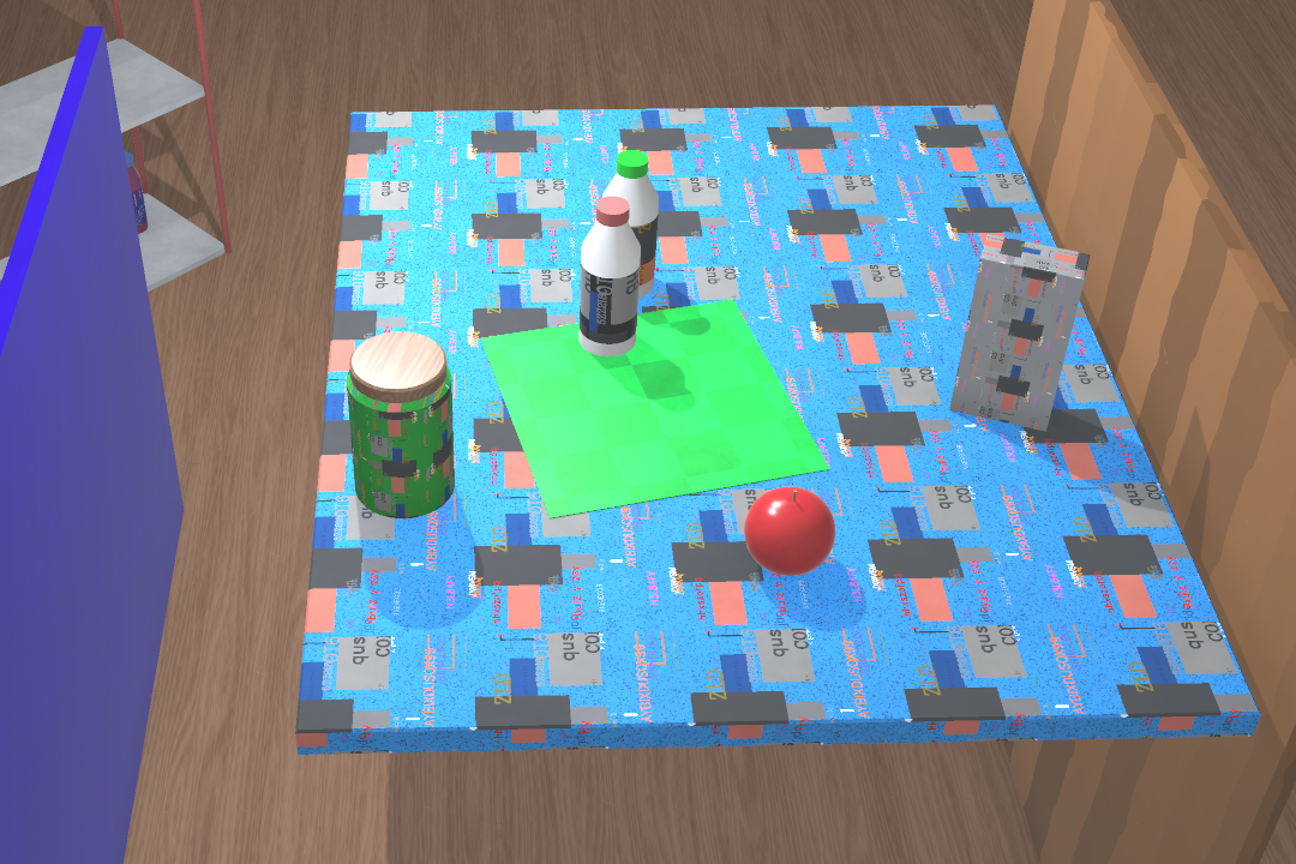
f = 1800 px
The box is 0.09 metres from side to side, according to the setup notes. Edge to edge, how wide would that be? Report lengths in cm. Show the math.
True span ≈ 9.0 cm (given)
No estimate is needed, so the answer is 9.0 cm.
